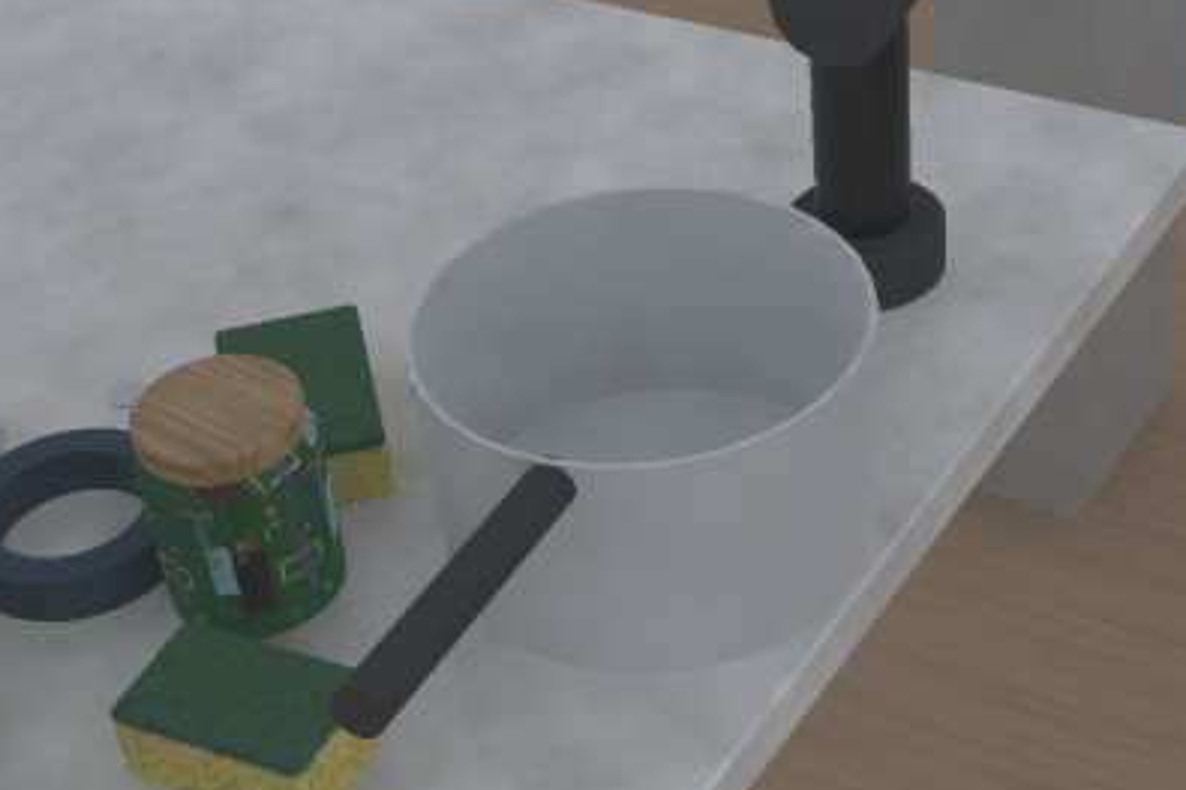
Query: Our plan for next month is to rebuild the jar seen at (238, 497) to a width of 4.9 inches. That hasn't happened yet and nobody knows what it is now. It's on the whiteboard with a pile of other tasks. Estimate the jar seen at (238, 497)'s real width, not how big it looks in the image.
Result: Around 3.1 inches.
